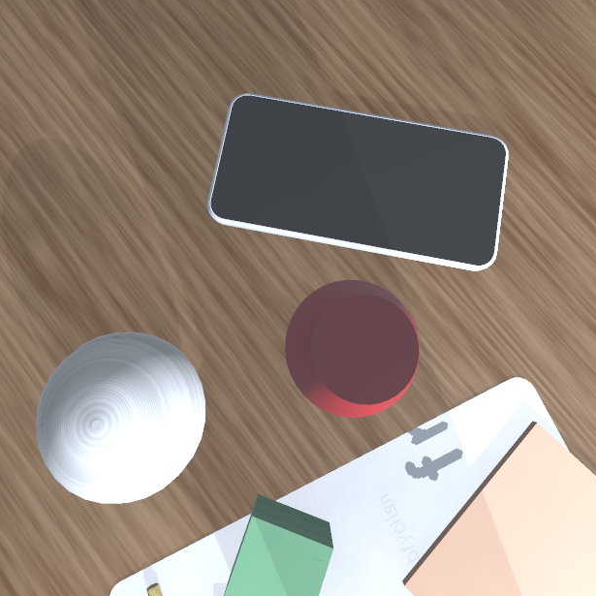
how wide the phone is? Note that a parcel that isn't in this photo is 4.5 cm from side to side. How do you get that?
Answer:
Distance ~ 30.7 cm
Edges: (348, 247), (373, 114)
Size in pixels = sqrt((373 - 348)**2 + (247 - 114)**2) = 135 px
Focal length ~ 590 px
Physical size = distance * size in pixels / focal length = 30.7 * 135 / 590 = 7.0 cm
